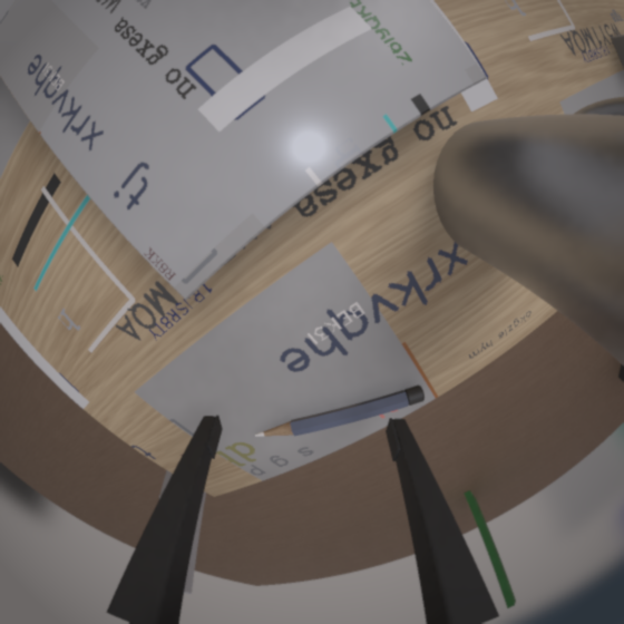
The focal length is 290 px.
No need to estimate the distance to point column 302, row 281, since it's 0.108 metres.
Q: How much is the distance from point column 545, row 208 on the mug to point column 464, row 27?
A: A straight line from point column 545, row 208 on the mug to point column 464, row 27 would be 0.089 metres long.
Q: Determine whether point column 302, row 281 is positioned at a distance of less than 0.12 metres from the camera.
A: Yes.
